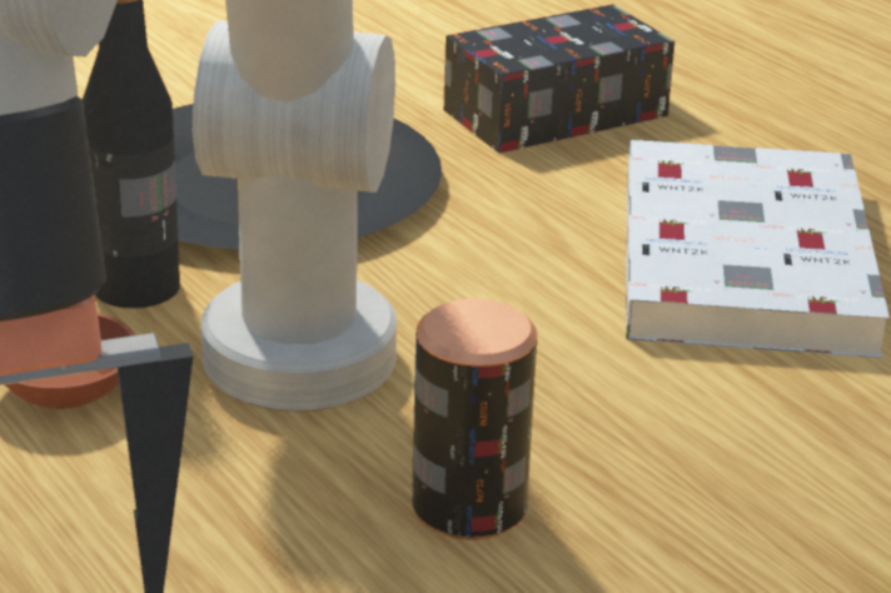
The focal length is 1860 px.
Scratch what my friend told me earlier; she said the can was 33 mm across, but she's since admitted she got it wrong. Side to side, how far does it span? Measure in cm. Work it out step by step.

Distance from the camera ≈ 101.7 cm
Edges: (414, 417), (532, 421)
Size in the image = √((532 − 414)² + (421 − 417)²) = 118 px
Physical size = distance from the camera × size in the image / focal length = 101.7 × 118 / 1860 = 6.5 cm
